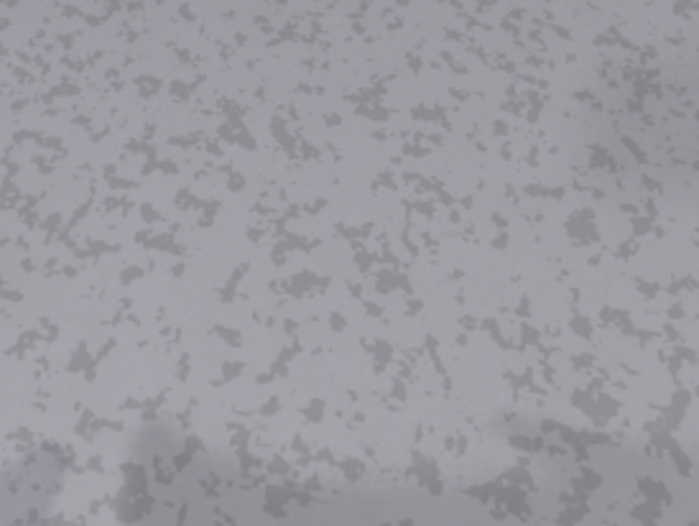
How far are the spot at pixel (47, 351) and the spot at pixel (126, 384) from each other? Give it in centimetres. ~3.6 cm.
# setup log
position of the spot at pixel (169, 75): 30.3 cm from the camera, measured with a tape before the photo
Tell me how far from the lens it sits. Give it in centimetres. 30.3 cm.
